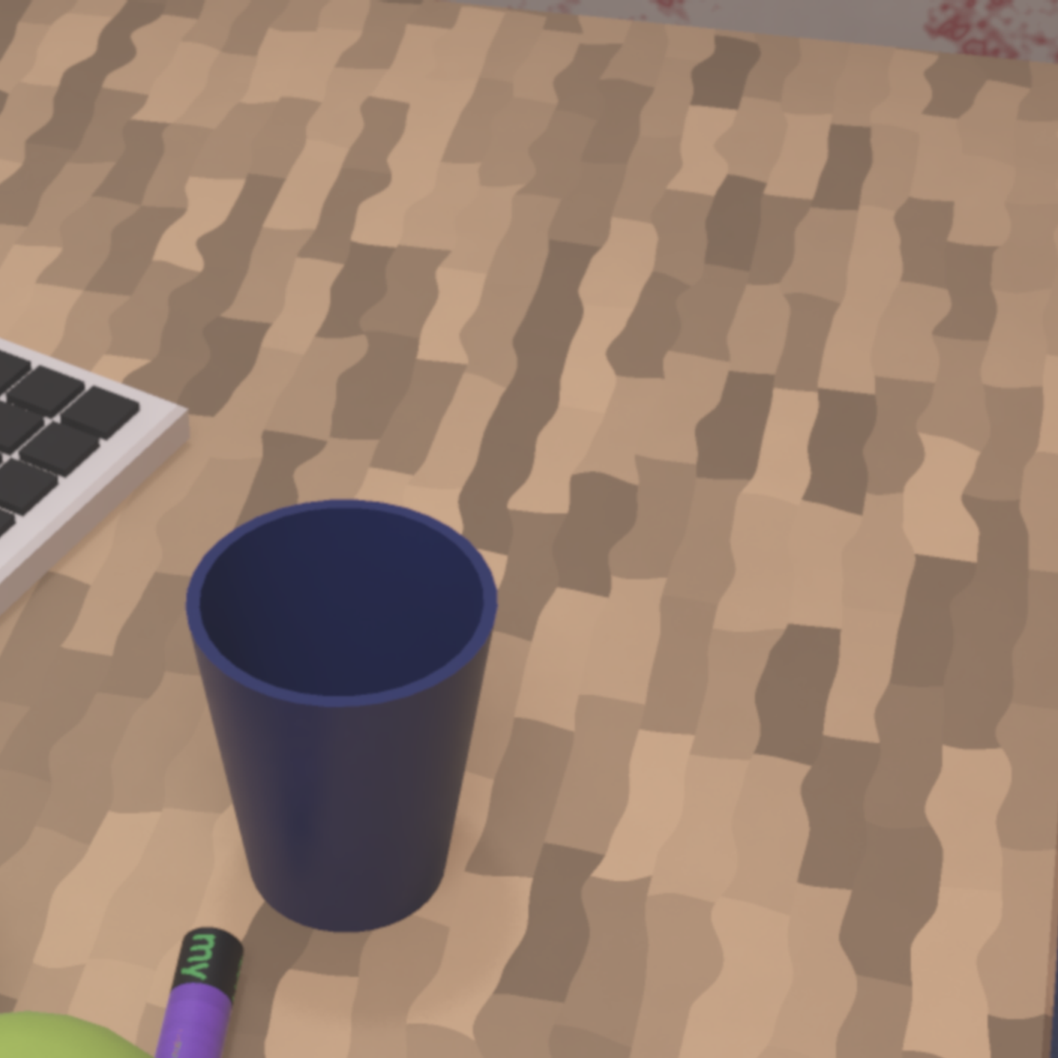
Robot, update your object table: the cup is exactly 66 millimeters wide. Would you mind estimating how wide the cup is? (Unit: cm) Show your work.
Real span = 6.6 cm, as given
So the width is 6.6 cm.
